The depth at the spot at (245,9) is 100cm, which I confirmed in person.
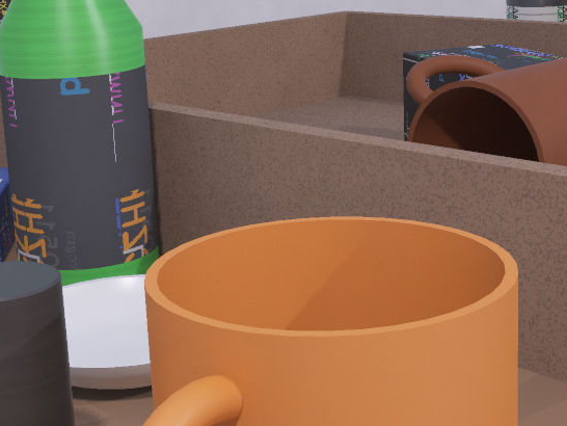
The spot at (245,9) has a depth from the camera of 100cm.
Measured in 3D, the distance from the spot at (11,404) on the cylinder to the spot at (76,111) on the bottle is 20.2cm.
